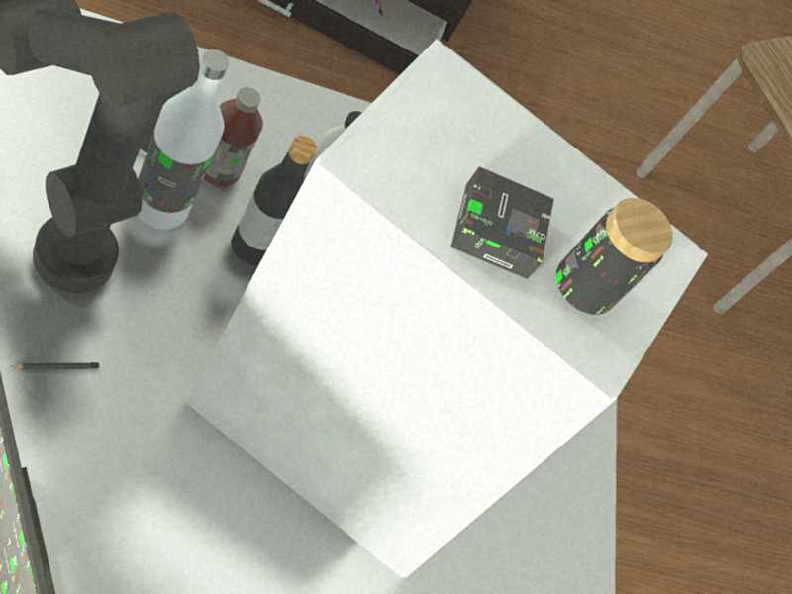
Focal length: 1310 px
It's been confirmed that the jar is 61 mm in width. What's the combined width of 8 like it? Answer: That comes to 488 mm.
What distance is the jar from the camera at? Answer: 1123 mm from the camera.
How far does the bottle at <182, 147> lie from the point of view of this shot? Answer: Depth: 1552 mm.
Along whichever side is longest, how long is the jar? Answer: 117 mm.
